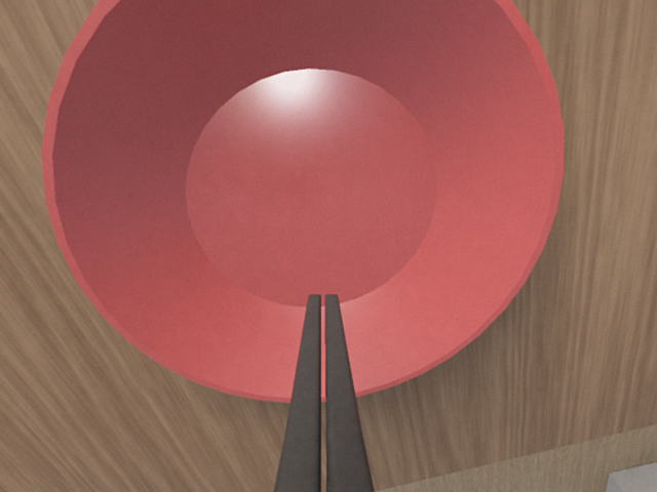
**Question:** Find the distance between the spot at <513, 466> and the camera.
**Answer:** 135 centimeters

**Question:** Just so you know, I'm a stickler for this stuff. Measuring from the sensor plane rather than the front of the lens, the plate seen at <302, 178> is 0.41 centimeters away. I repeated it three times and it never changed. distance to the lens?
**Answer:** It looks closer to 15 centimeters, so I'd double-check that 0.41 centimeters.

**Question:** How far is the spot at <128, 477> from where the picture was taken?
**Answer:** 22 centimeters

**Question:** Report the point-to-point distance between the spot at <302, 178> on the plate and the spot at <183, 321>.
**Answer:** 8 centimeters

